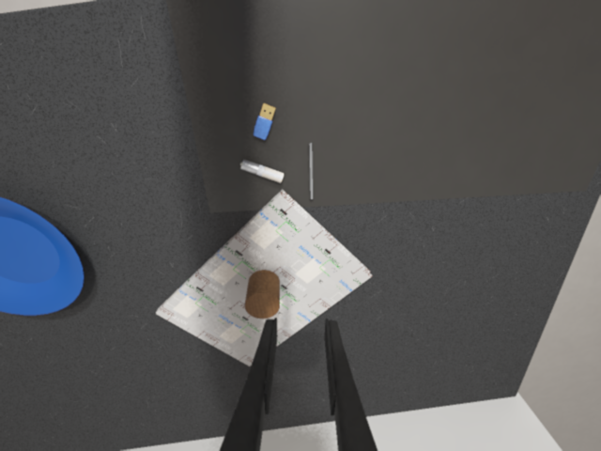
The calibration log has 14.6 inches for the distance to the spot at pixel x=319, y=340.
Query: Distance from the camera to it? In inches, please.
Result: 14.6
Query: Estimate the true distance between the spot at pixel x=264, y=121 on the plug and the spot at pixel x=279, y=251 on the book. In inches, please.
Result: 5.1
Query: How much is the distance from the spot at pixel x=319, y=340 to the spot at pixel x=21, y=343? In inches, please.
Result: 14.5
